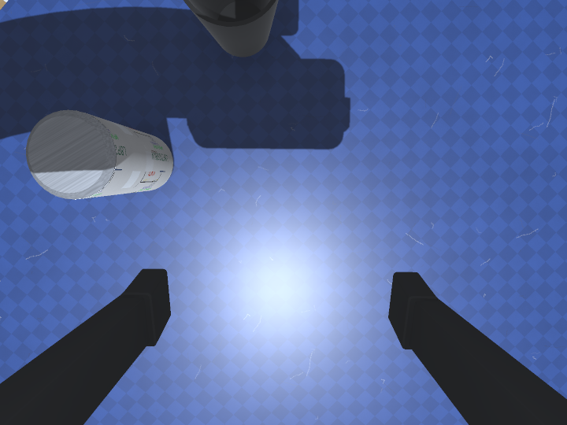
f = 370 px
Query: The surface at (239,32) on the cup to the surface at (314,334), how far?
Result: 281mm
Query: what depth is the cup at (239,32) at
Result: 260mm
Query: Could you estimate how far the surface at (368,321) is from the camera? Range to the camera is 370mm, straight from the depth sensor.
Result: 370mm
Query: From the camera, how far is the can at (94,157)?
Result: 216mm
